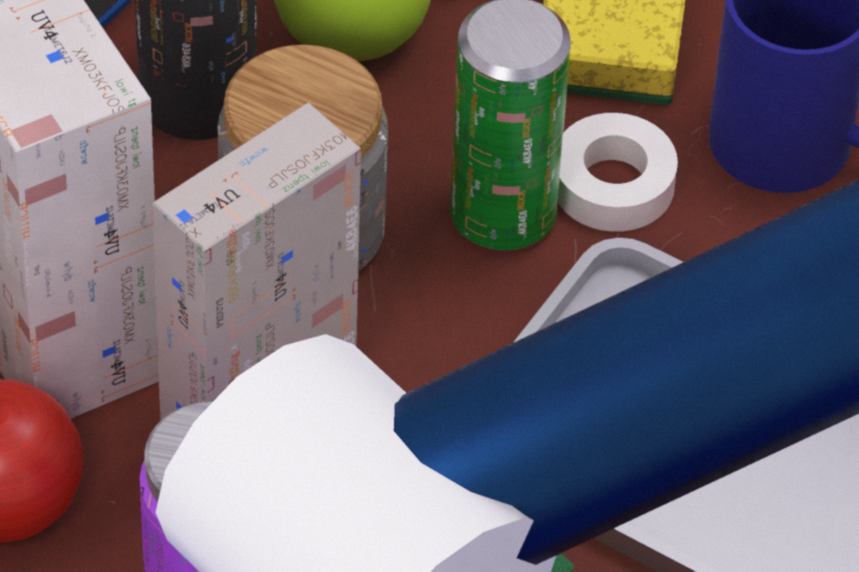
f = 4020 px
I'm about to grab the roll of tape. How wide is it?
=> 6 centimeters
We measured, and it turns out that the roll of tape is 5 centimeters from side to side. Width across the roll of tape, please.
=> 5 centimeters
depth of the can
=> 169 centimeters
